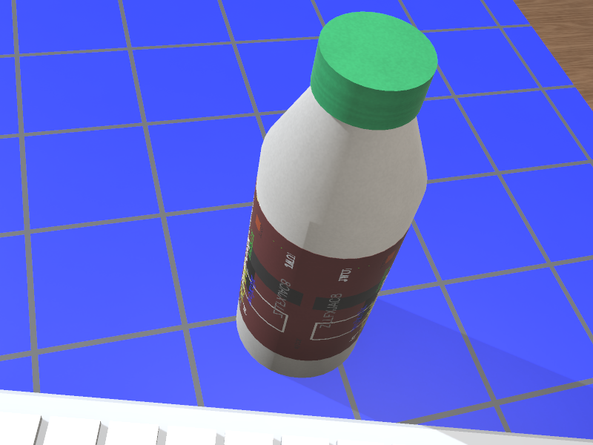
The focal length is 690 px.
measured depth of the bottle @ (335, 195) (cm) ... 18
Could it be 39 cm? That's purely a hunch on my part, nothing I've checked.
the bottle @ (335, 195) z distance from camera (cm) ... 18
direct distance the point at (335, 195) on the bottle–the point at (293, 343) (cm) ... 8
